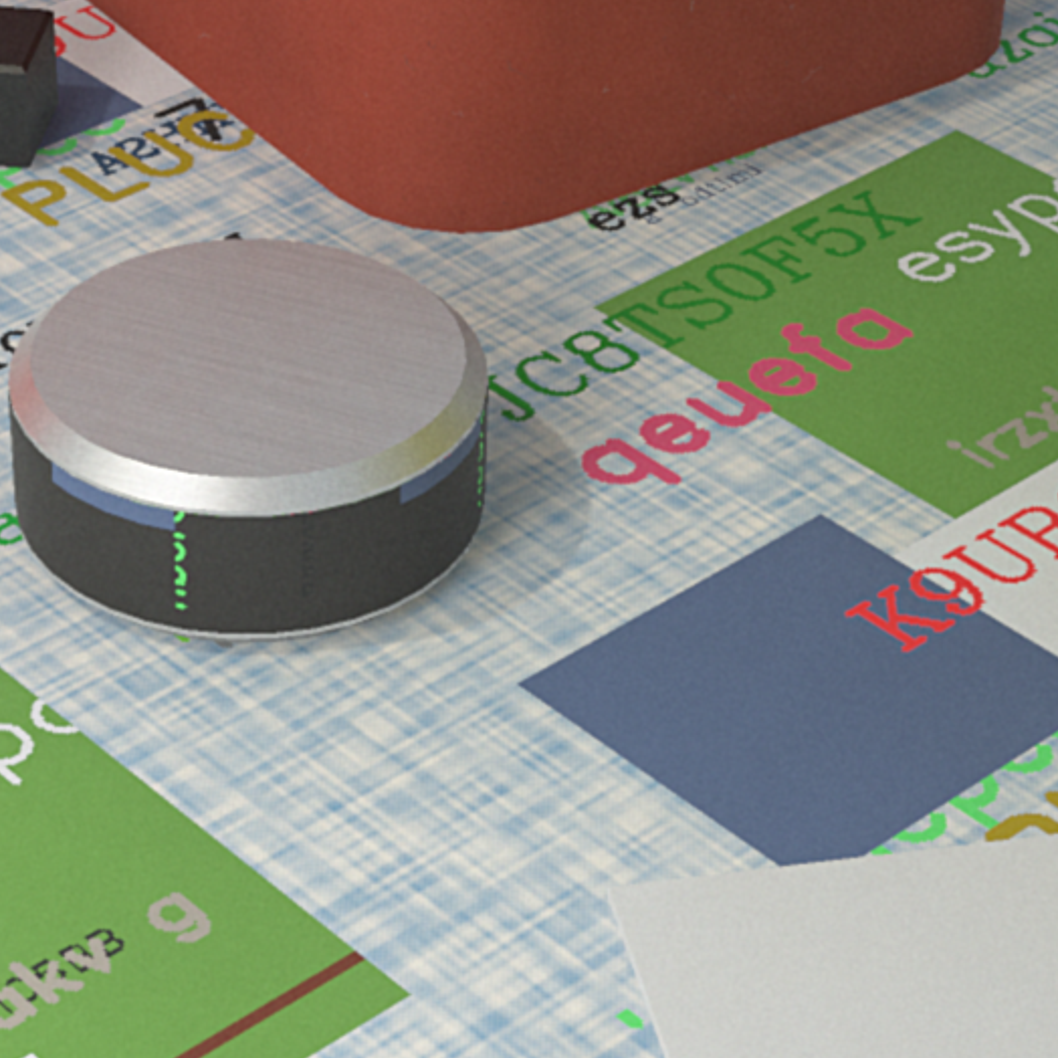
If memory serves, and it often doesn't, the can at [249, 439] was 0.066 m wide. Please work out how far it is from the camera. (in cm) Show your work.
Real size ≈ 8.3 cm
Edges: (11, 440), (485, 440)
Size in the image = 485 − 11 = 474 px
Focal length ≈ 3510 px
Distance = focal length × real size / size in the image = 3510 × 8.3 / 474 = 61.5 cm
